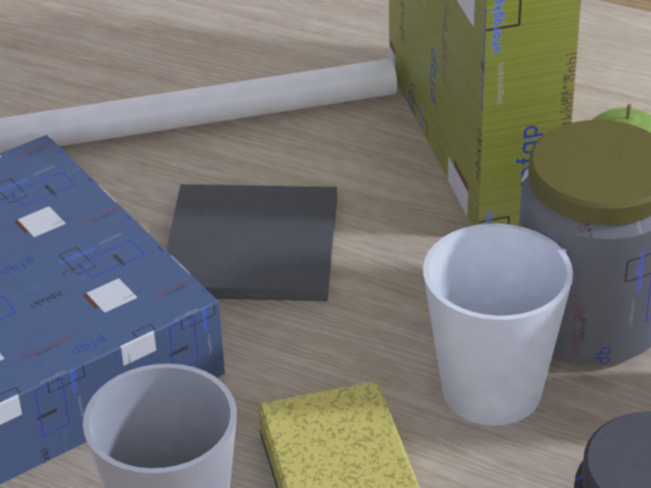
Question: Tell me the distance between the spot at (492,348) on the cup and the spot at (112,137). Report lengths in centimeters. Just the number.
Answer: 37.4

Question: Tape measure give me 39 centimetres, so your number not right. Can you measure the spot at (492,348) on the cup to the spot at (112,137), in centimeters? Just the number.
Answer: 39

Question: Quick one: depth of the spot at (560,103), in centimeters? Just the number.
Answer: 108.8

